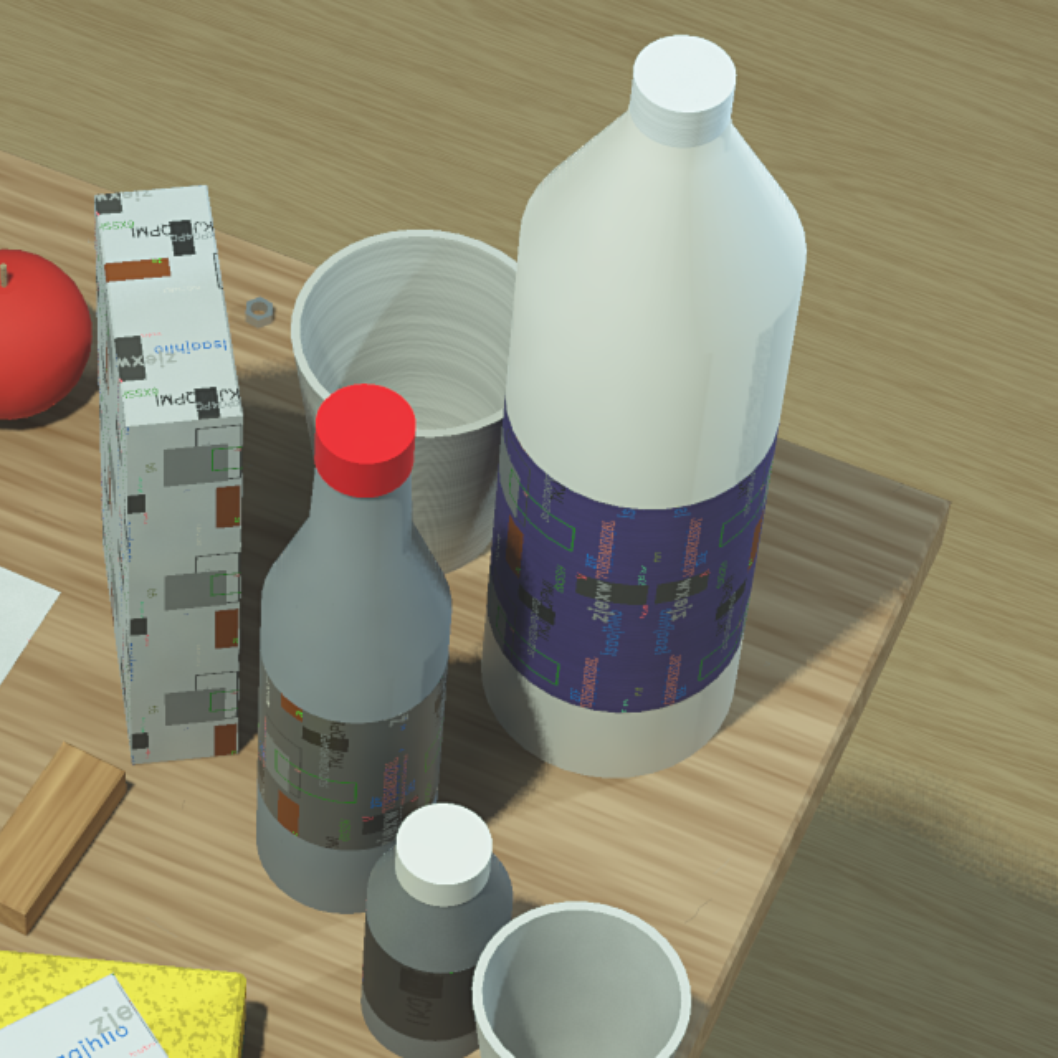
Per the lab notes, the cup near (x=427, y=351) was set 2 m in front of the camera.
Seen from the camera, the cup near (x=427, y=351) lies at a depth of 2 m.
